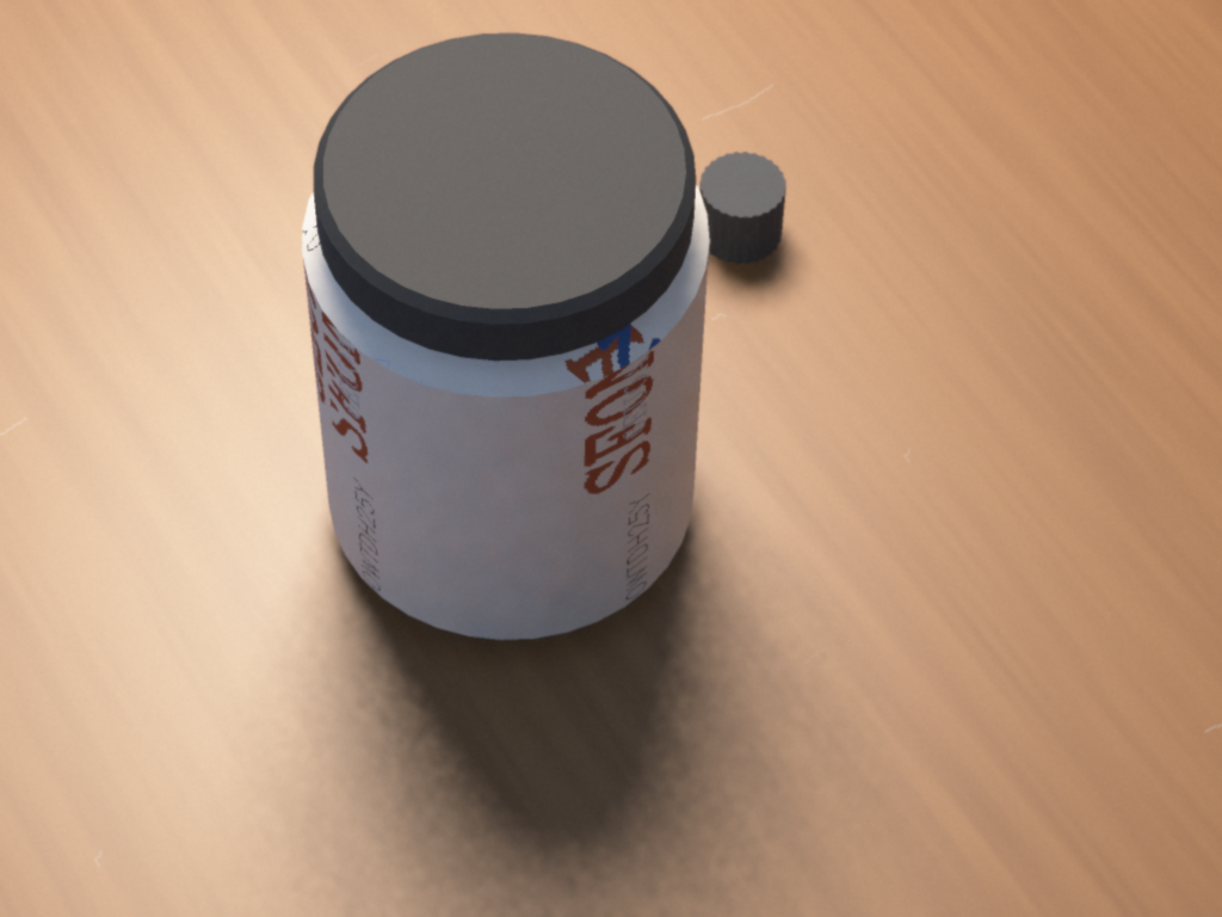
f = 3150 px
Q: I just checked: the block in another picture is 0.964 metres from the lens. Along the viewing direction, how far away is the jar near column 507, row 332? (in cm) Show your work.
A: Physical span ≈ 7.6 cm
Opposite edges: (312, 336), (703, 336)
Apparent span = 703 − 312 = 391 px
Distance = focal length × physical span / apparent span = 3150 × 7.6 / 391 = 61.2 cm
